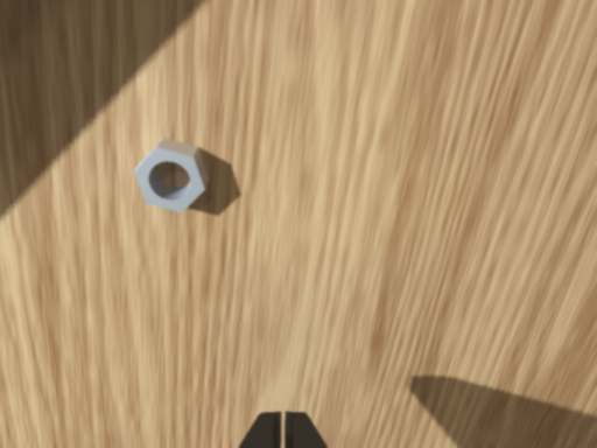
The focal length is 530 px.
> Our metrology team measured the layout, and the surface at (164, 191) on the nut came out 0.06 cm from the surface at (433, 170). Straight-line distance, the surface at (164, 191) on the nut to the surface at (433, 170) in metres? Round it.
About 0.06m, going by the photo. Is 0.06 cm a typo?
